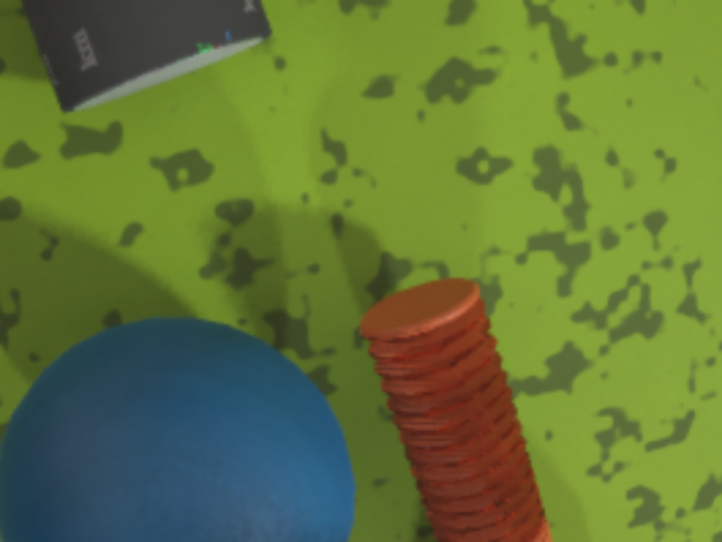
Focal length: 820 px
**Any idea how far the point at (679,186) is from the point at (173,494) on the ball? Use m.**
0.083 m

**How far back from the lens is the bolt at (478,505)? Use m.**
0.101 m

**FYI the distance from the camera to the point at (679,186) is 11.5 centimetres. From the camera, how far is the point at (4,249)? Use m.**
0.106 m

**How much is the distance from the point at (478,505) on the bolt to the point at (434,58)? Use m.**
0.058 m

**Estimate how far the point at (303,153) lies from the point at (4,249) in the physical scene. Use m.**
0.043 m

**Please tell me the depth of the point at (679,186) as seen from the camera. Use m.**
0.115 m

